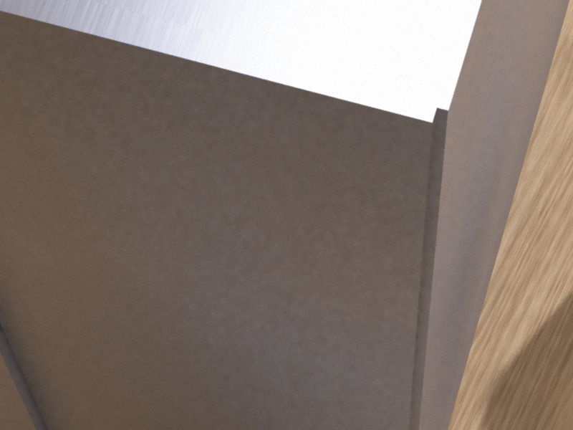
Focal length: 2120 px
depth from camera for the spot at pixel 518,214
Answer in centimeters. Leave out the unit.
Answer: 126.3
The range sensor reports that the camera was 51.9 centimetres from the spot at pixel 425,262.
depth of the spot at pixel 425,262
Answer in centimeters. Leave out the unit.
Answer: 51.9
